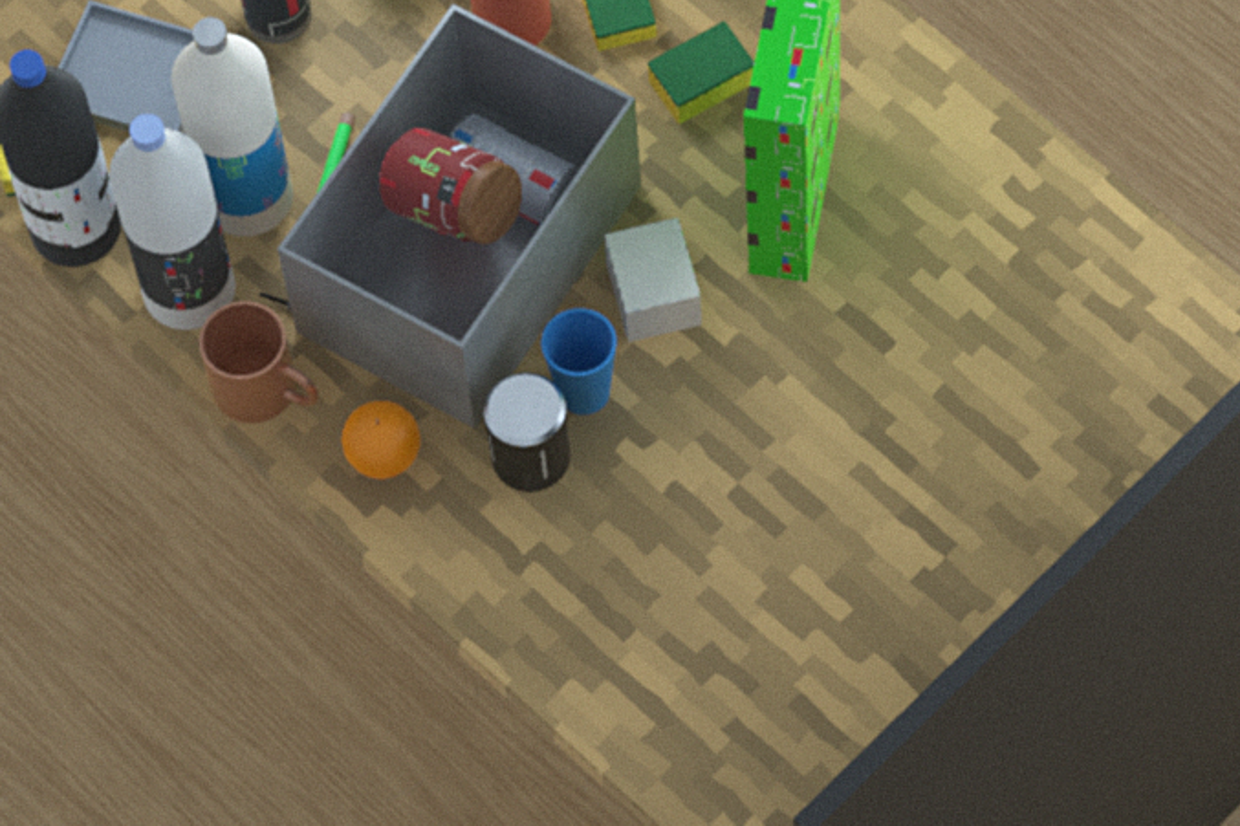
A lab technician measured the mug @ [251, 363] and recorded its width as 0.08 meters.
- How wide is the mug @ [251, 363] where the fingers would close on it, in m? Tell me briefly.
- That's given as 0.08 meters.
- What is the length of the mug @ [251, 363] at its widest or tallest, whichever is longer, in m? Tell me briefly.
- It's 0.12 meters long.
